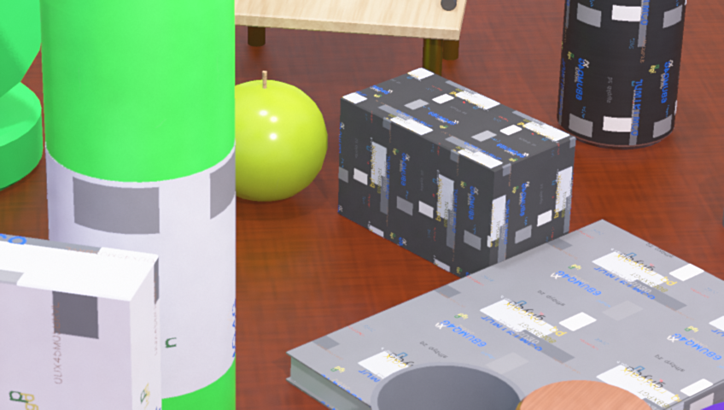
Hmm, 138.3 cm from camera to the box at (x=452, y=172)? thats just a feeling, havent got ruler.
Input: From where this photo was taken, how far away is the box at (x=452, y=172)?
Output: 127.5 cm
